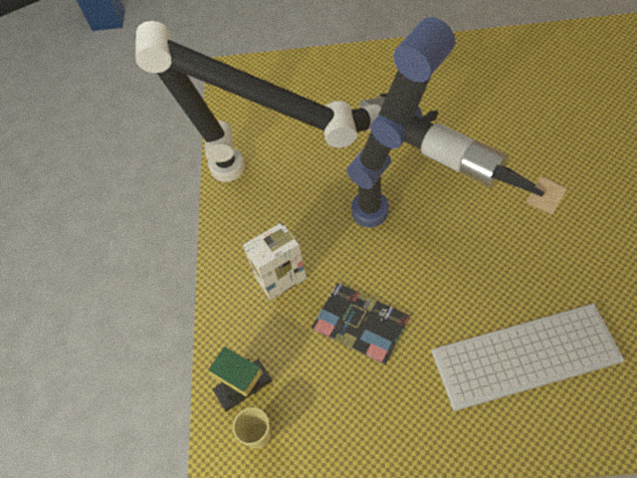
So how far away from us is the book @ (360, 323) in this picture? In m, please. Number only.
1.35

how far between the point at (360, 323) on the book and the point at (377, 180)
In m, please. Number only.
0.31

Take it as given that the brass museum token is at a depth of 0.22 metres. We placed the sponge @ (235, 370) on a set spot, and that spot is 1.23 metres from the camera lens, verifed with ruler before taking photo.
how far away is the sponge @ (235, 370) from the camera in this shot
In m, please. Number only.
1.23

